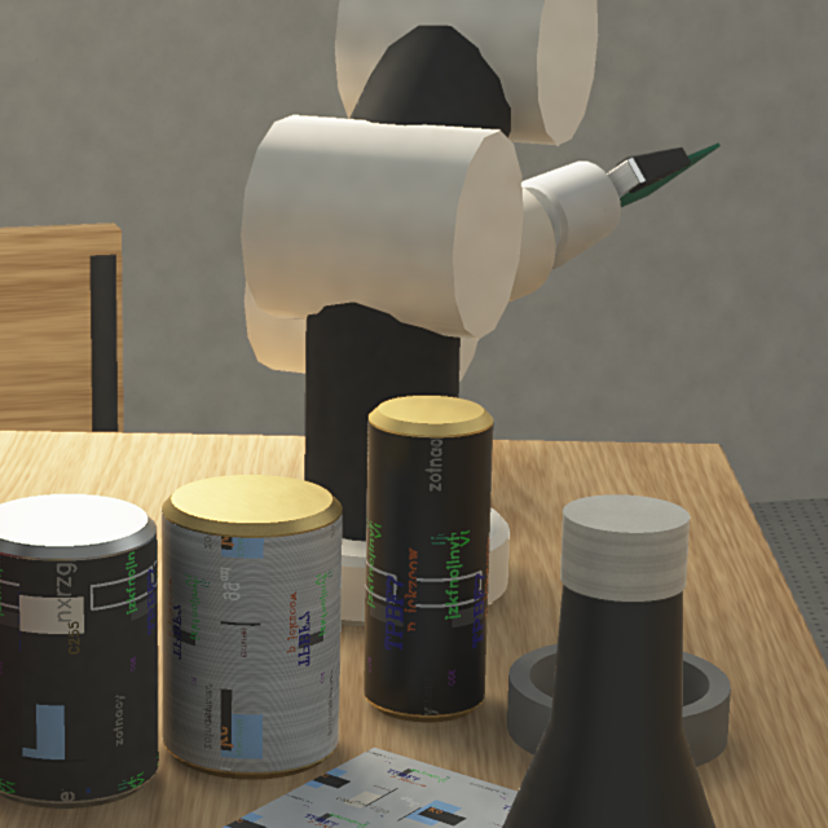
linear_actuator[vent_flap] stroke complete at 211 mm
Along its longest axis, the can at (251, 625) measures 126 mm.
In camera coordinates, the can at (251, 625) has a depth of 980 mm.
